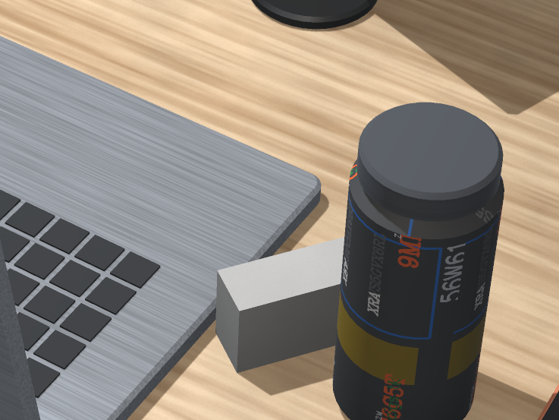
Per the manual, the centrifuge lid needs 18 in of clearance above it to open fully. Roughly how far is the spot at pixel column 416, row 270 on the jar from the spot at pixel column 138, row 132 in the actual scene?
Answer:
Approximately 9 in.
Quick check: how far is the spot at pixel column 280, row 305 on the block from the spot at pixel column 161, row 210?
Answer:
Approximately 4 in.
